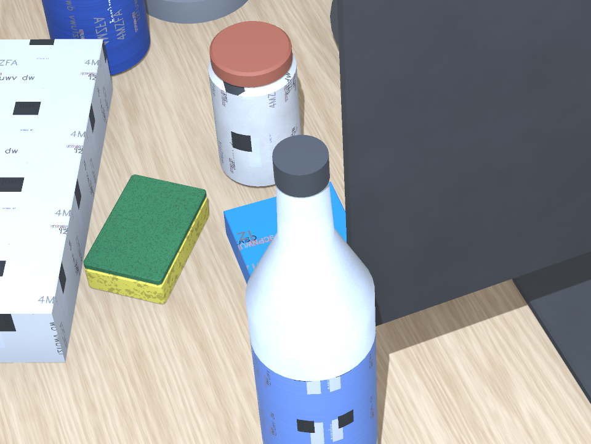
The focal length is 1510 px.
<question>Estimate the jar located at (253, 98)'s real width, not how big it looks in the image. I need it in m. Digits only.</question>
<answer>0.065</answer>
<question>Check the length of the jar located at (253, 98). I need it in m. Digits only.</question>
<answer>0.131</answer>
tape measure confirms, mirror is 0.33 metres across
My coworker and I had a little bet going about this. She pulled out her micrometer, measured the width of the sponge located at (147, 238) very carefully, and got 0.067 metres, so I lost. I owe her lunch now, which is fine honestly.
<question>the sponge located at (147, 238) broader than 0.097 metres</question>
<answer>No.</answer>
